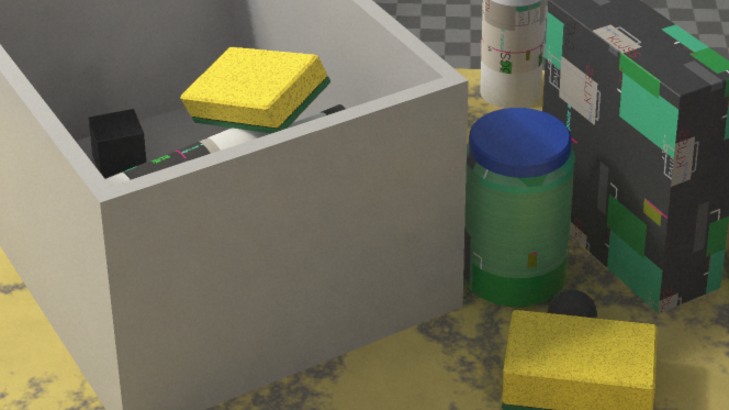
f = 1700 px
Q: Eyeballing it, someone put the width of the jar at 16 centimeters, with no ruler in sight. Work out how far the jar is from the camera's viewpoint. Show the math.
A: Real size ~ 8.3 cm
Opposite edges: (466, 206), (570, 209)
Size in pixels = sqrt((570 - 466)**2 + (209 - 206)**2) = 104 px
Distance from the camera = focal length * real size / size in pixels = 1700 * 8.3 / 104 = 135.7 cm
